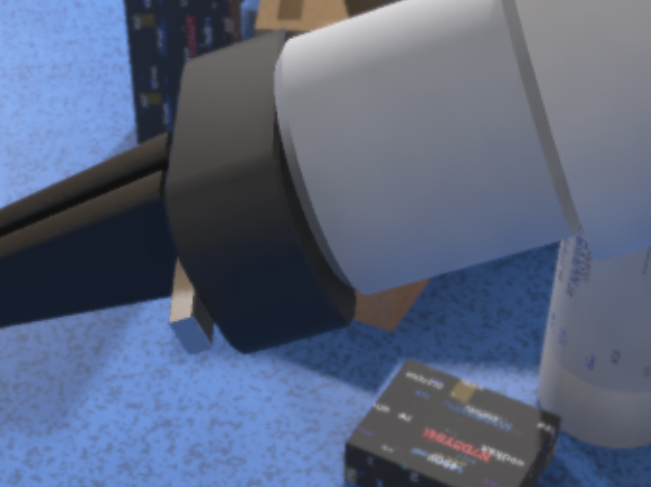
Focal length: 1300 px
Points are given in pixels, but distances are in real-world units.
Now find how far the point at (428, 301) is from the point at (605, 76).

0.513 m

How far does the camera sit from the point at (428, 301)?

0.758 m

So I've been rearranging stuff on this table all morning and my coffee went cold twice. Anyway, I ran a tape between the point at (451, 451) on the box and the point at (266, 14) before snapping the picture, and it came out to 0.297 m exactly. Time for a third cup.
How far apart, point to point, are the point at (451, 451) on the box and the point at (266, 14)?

0.297 m

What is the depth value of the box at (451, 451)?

0.628 m

